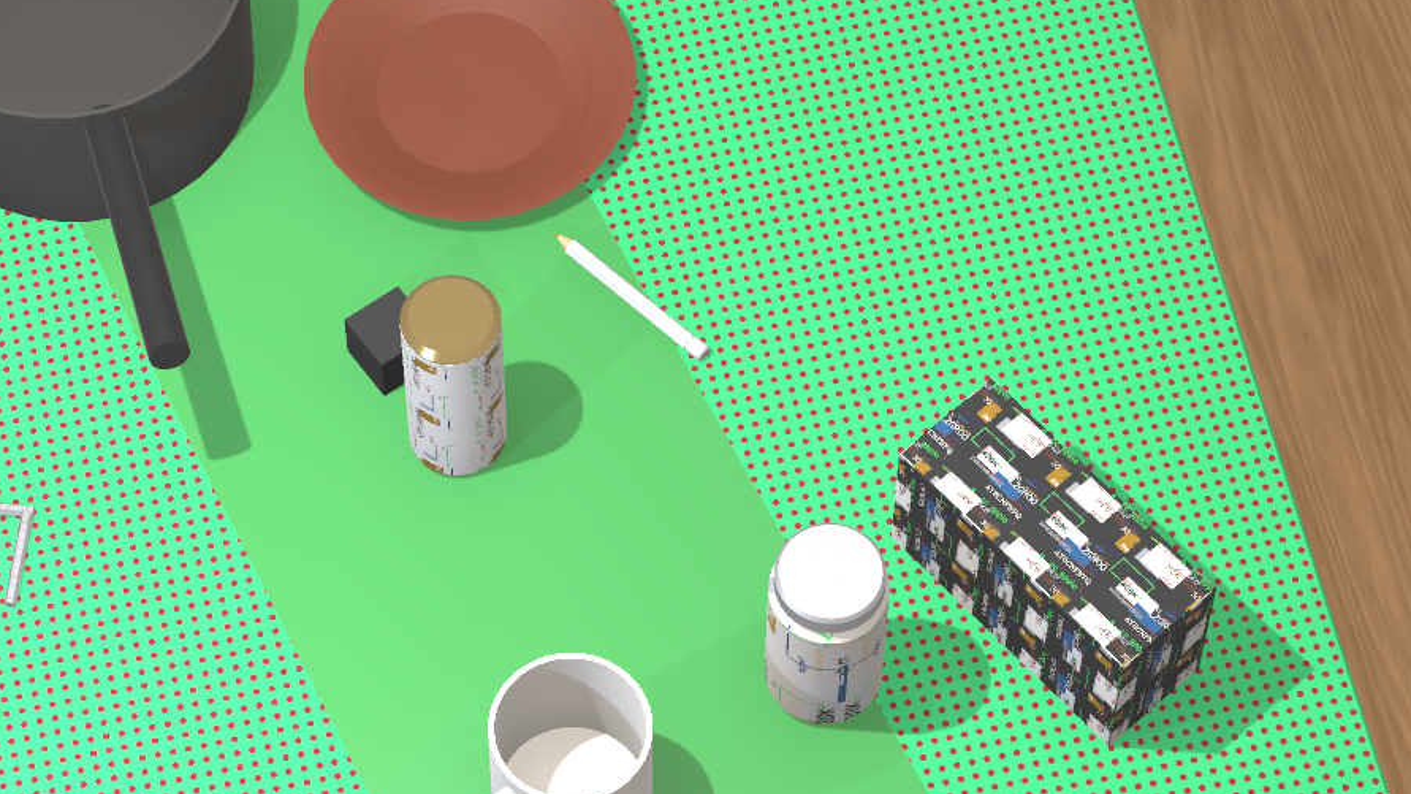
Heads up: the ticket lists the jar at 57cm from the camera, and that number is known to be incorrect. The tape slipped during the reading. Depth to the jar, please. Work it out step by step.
Actual span: about 6.1 cm
Edges: (766, 620), (885, 626)
Apparent span = sqrt((885 - 766)^2 + (626 - 620)^2) = 119 px
Focal length: about 5180 px
Distance = focal length * actual span / apparent span = 5180 * 6.1 / 119 = 265.5 cm
